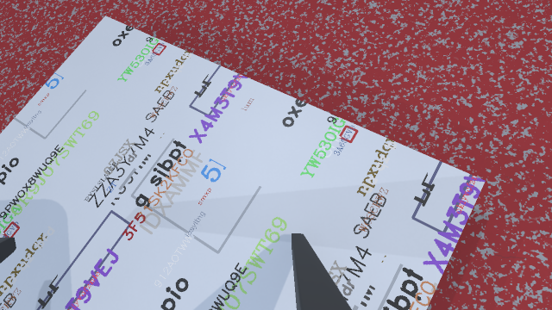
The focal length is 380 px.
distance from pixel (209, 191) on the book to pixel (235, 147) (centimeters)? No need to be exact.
approx 2 cm
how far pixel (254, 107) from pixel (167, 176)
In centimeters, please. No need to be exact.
approx 4 cm
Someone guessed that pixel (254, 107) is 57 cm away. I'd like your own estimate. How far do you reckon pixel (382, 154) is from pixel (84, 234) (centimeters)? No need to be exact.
~11 cm
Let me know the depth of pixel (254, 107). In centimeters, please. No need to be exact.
Pixel (254, 107) sits about 15 cm away.
